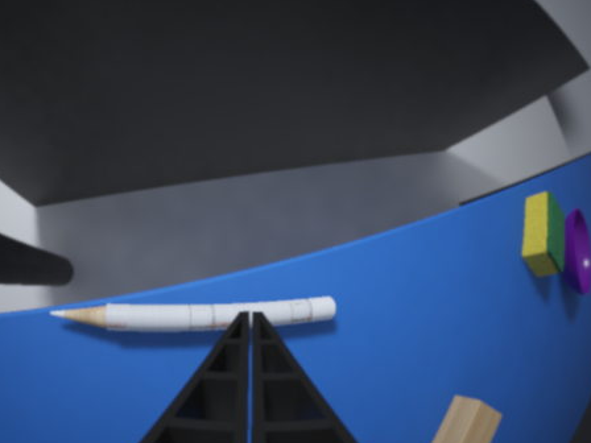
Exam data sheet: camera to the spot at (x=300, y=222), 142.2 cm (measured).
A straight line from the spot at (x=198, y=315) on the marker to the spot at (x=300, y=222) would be 124.1 cm long.
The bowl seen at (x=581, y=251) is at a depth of 50.6 cm.
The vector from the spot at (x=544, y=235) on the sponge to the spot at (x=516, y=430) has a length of 31 cm.
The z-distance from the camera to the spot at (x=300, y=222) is 142.2 cm.
